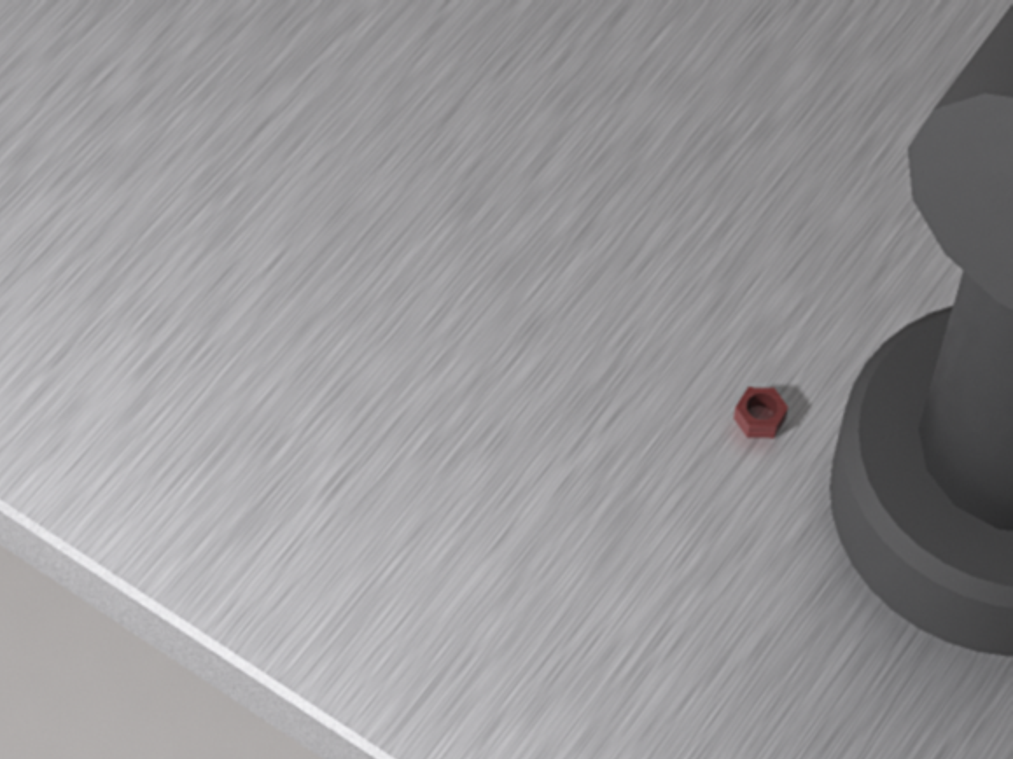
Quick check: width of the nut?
The nut has a width of 1.4 cm.
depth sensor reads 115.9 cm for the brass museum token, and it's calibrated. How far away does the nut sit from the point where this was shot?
The nut has a depth from the camera of 75.7 cm.
